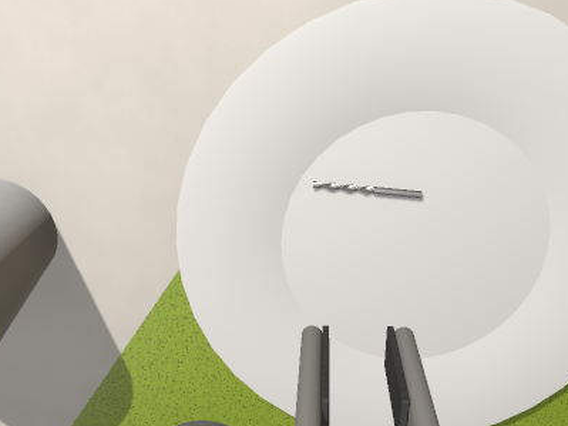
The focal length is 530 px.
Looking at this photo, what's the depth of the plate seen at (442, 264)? Approximately 286 mm.
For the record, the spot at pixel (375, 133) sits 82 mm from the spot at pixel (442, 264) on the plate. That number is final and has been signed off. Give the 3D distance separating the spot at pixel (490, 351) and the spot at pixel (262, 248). Approximately 146 mm.
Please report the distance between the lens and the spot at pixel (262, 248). Approximately 284 mm.
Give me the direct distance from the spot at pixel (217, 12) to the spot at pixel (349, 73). Approximately 67 mm.
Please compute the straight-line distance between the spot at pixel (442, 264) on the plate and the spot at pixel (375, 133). 82 mm.
